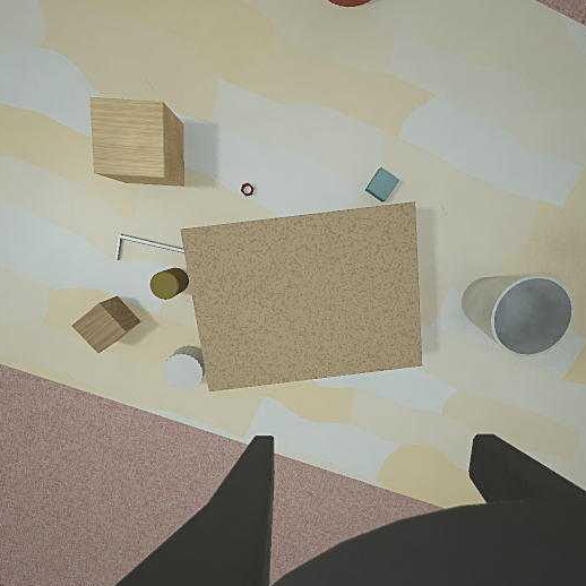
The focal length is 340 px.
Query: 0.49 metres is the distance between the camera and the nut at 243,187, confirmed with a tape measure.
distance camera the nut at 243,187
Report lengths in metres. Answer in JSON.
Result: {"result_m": 0.49}
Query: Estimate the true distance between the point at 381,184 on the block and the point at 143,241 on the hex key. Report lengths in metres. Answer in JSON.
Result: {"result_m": 0.36}
